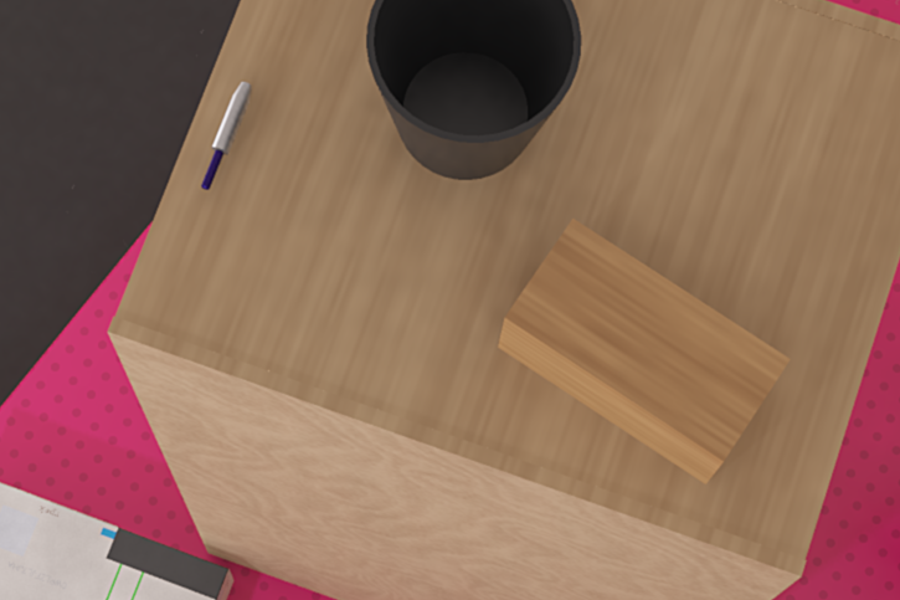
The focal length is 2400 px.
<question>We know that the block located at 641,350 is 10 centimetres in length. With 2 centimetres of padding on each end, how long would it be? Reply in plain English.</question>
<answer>Going by the figure you gave, it's 14 centimetres.</answer>
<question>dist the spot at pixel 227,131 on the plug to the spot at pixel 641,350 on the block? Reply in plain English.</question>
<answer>20 centimetres</answer>
